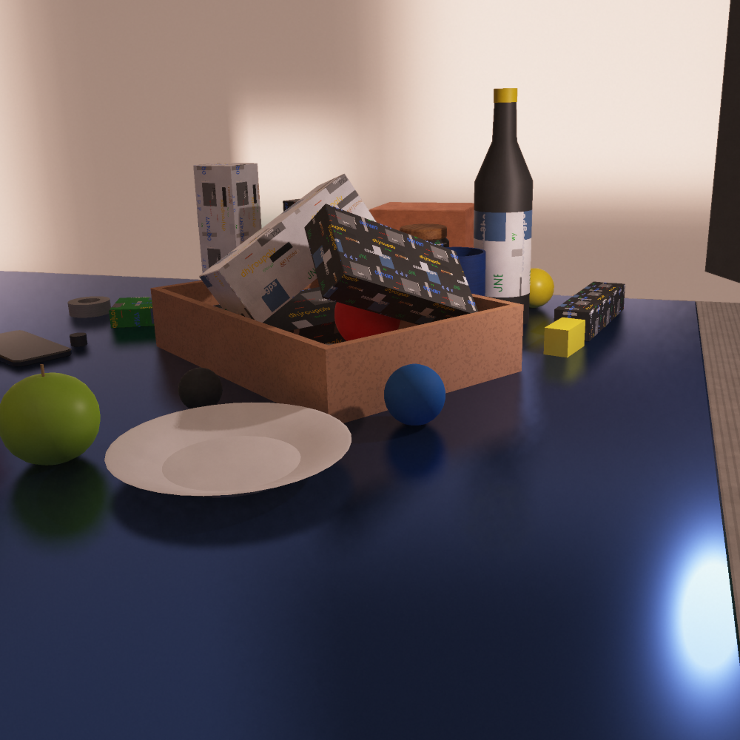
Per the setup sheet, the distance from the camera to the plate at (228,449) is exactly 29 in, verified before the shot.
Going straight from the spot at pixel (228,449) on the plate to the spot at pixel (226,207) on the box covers 28 in.
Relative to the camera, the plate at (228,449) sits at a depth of 29 in.
